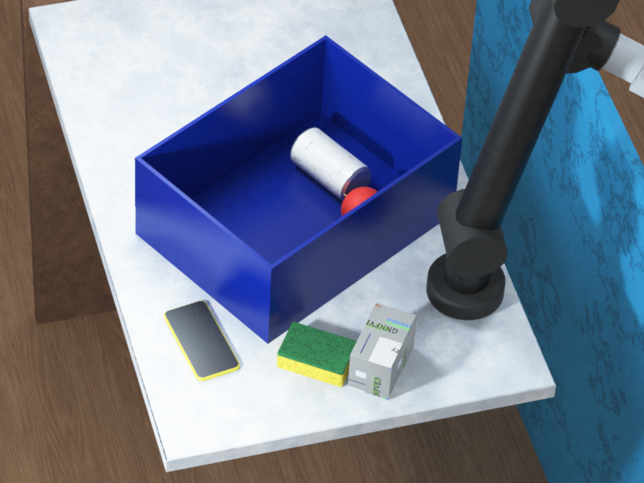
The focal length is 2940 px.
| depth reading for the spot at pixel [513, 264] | 525 centimetres. |
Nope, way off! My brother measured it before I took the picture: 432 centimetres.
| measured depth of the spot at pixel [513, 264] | 432 centimetres. |
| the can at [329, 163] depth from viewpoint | 377 centimetres. |
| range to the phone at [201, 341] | 362 centimetres. |
